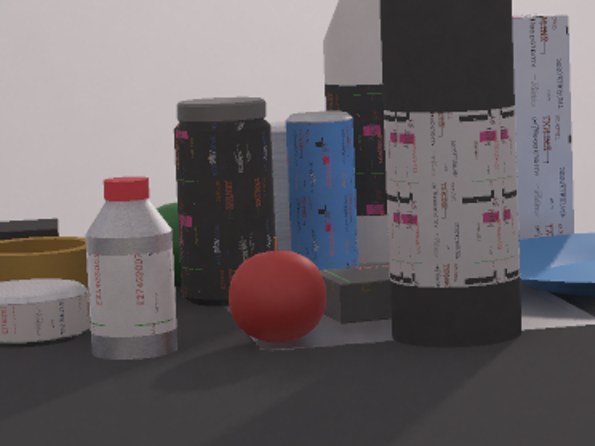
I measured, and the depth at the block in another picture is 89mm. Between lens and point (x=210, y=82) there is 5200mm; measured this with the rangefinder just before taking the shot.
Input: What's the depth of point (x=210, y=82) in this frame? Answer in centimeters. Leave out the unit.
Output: 520
